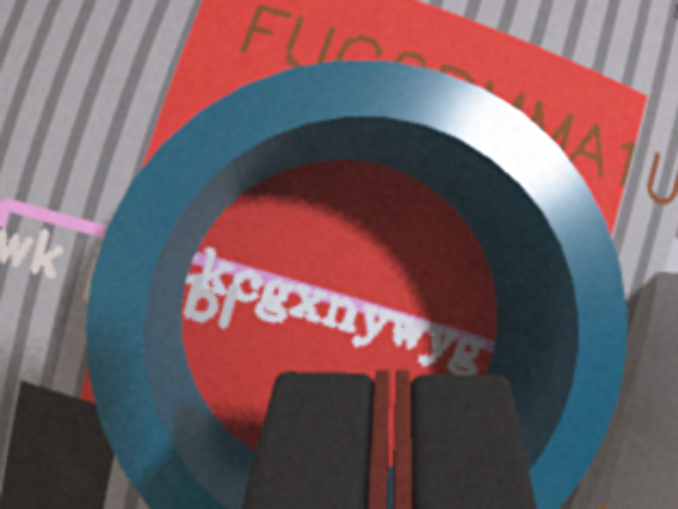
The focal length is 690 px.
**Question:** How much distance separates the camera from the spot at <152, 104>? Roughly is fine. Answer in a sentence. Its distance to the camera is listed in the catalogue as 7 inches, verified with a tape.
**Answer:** The camera is separated from the spot at <152, 104> by 7 inches.

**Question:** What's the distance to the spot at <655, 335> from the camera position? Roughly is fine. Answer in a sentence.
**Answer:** The camera is separated from the spot at <655, 335> by 7 inches.

